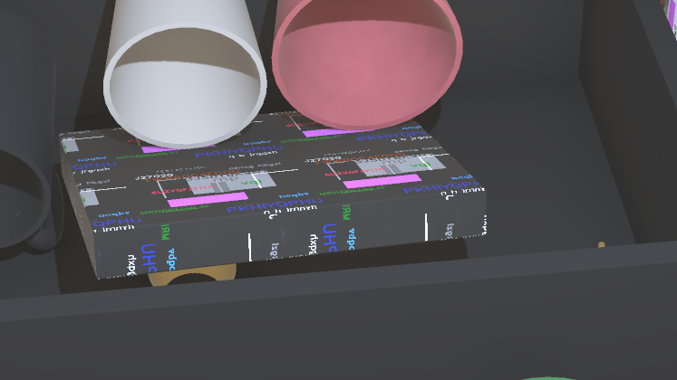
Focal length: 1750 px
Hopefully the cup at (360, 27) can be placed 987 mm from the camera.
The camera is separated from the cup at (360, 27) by 908 mm.
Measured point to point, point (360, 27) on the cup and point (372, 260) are 121 mm apart.
